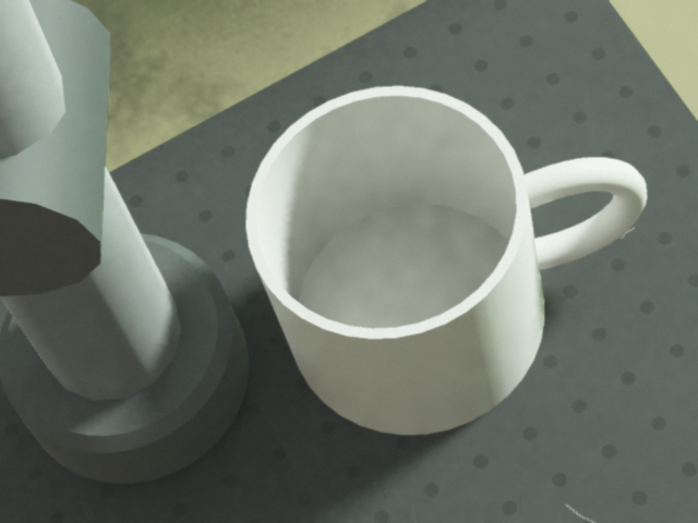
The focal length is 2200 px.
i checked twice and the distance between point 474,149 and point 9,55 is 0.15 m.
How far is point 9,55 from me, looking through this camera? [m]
The camera is 0.39 m from point 9,55.
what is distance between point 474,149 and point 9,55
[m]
0.15 m
